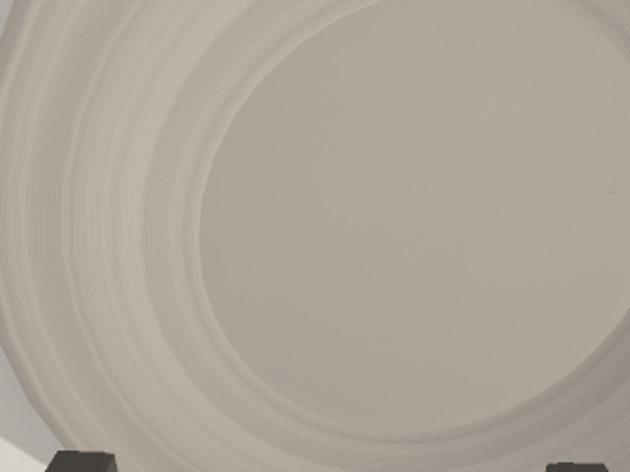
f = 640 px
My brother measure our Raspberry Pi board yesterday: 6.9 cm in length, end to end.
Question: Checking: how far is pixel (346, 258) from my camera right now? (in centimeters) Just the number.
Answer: 20.1

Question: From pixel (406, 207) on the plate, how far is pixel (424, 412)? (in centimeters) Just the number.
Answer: 8

